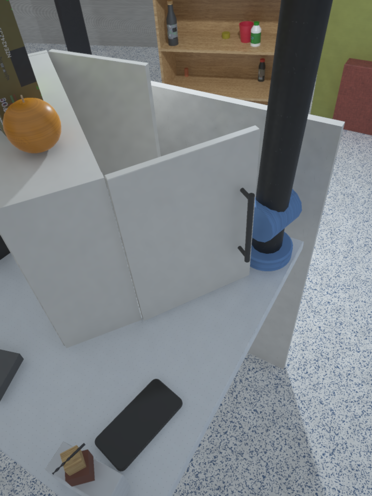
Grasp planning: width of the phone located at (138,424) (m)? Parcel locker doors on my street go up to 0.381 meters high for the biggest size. Around 0.072 meters
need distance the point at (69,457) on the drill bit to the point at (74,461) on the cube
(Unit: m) Around 0.008 meters
